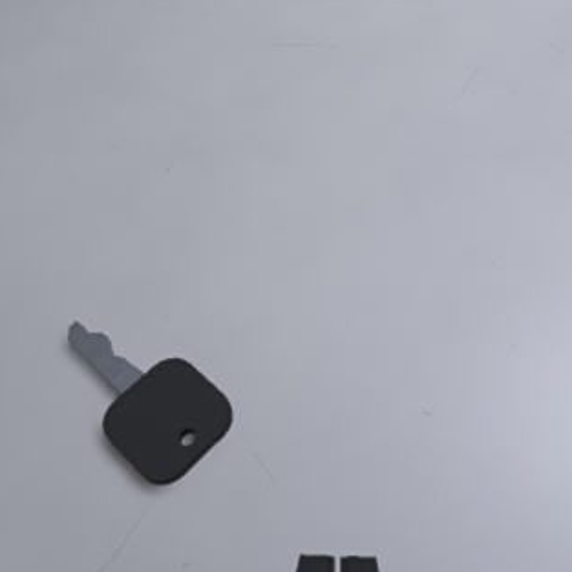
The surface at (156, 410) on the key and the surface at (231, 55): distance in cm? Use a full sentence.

The direct distance between the surface at (156, 410) on the key and the surface at (231, 55) works out to 13.2 cm.

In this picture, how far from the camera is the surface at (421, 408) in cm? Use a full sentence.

The distance from the camera to the surface at (421, 408) is 17.3 cm.

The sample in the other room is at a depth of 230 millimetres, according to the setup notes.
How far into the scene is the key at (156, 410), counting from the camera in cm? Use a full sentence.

The z-distance from the camera to the key at (156, 410) is 17.9 cm.

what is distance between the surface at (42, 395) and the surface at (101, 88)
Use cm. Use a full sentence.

The distance from the surface at (42, 395) to the surface at (101, 88) is 11.3 cm.

